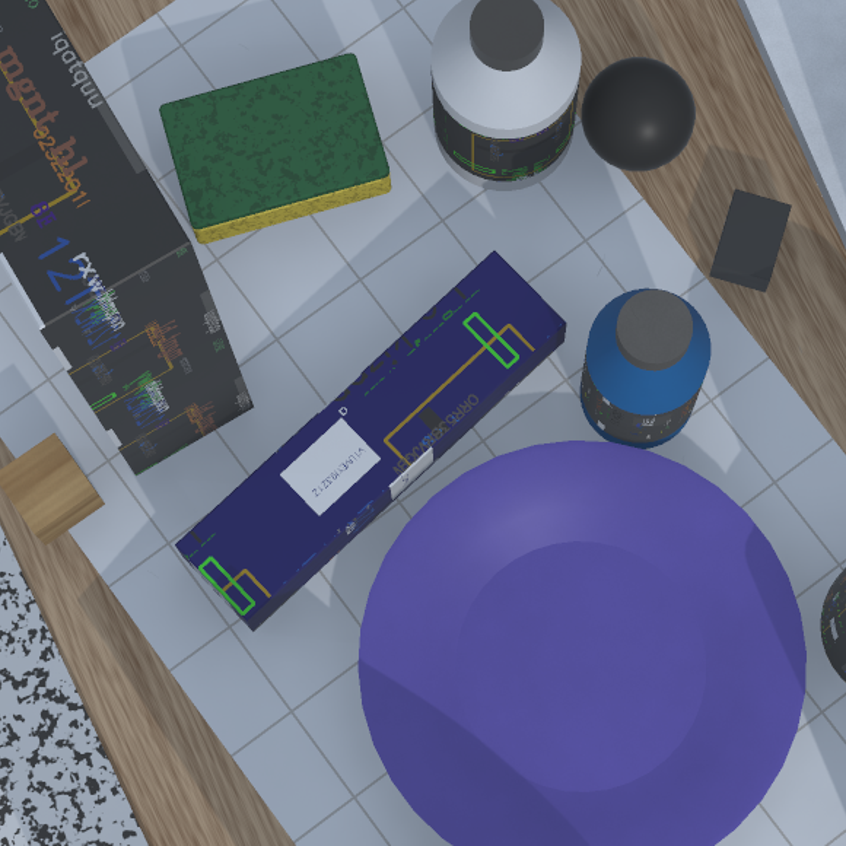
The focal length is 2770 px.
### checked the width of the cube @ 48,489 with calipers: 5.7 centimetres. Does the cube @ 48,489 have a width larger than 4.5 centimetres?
yes

